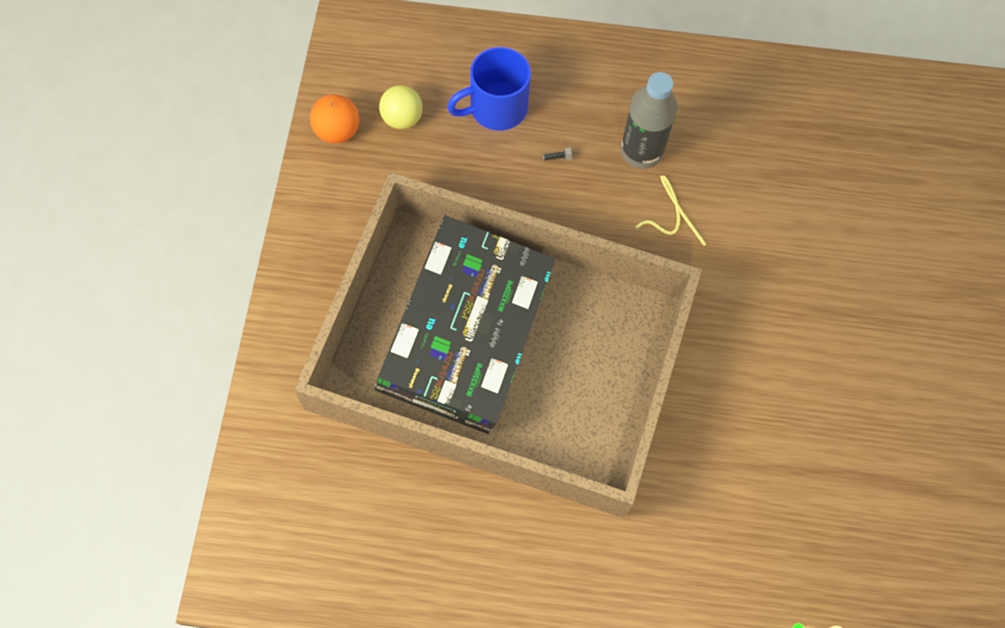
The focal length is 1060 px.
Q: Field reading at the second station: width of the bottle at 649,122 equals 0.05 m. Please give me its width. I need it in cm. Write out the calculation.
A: Actual span = 5.0 cm (from the question)
Answer: 5.0 cm
